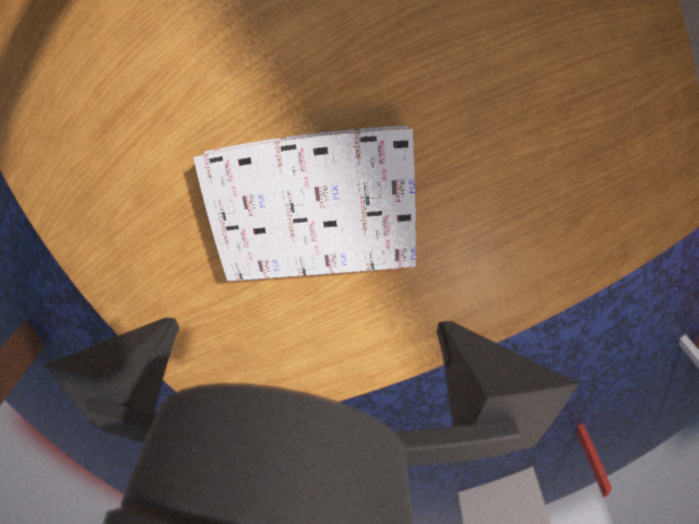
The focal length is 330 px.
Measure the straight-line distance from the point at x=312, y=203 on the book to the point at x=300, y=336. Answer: ~194 mm
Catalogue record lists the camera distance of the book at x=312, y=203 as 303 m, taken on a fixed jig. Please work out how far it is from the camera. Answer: Roughly 303 mm. The 303 m figure must have the wrong number or unit.
